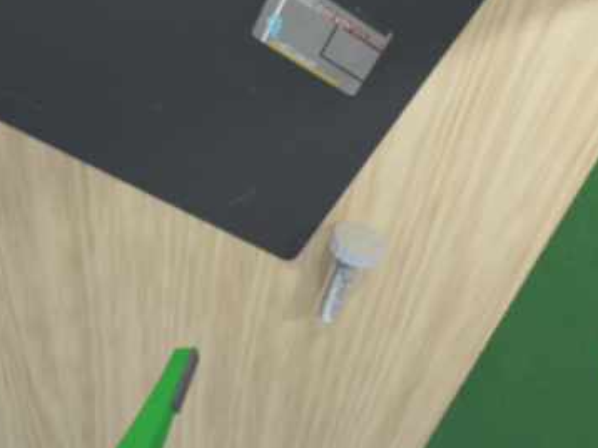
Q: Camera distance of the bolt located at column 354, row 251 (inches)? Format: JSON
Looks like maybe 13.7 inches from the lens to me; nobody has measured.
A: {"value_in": 15}
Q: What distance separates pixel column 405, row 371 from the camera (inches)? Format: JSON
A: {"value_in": 20.6}
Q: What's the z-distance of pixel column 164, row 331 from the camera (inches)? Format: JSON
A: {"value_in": 20.5}
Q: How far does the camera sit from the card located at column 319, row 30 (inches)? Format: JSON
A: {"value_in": 13}
